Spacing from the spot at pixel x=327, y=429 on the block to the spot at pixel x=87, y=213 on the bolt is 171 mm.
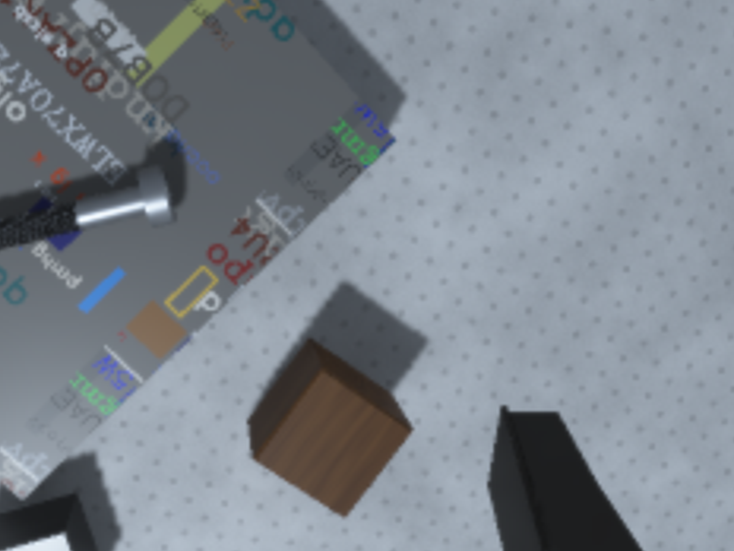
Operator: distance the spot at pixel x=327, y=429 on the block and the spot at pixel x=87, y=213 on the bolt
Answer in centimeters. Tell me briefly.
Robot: 17.1 cm
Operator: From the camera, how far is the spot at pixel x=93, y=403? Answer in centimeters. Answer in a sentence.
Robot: The depth is 50.7 cm.
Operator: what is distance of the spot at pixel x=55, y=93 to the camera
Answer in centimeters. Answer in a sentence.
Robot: The depth is 47.3 cm.
